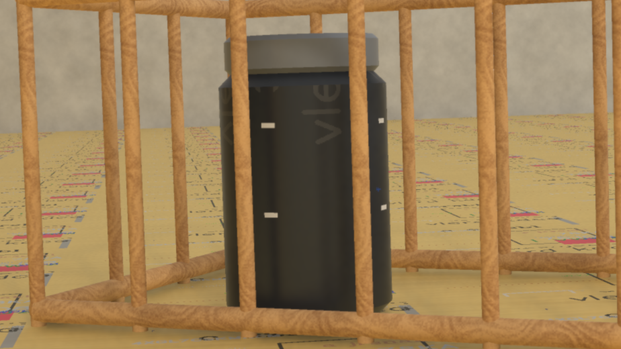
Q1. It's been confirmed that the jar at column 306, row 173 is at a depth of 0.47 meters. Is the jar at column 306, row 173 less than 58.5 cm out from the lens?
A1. yep

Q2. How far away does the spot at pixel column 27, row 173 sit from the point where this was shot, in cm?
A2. 49.6 cm.

